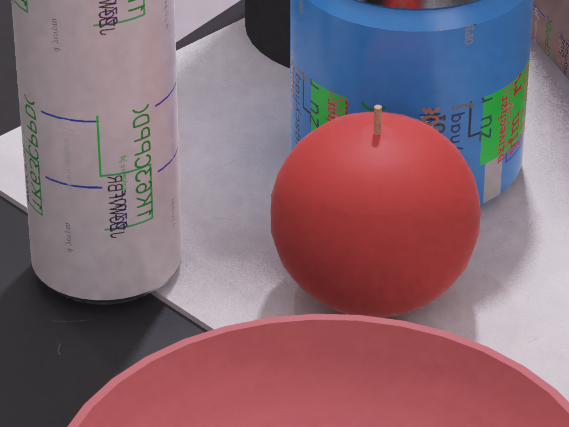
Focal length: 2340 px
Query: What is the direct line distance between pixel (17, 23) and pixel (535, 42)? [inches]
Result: 10.7 inches.
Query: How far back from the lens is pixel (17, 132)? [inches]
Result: 35.4 inches.
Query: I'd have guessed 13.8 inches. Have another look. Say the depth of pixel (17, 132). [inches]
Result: 35.4 inches.
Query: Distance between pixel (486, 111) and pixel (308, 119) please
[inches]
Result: 2.6 inches.
